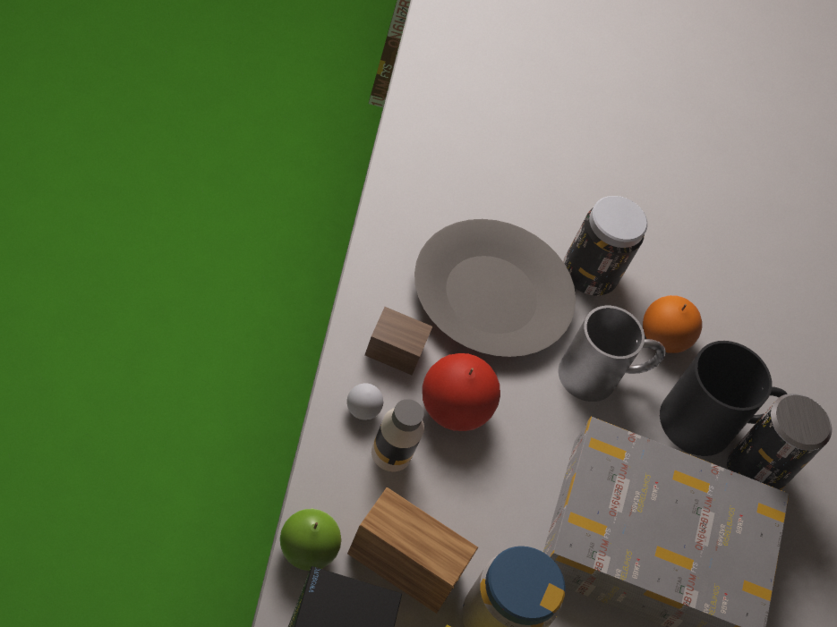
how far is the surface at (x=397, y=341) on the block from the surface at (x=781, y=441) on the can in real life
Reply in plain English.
Approximately 1.3 ft.
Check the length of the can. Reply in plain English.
0.3 ft, roughly.
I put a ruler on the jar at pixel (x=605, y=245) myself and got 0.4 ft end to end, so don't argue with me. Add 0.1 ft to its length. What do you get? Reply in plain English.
It works out to 0.5 ft.
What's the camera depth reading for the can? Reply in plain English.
4.7 ft from the camera.
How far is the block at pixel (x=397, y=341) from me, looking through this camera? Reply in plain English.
The depth is 5 ft.
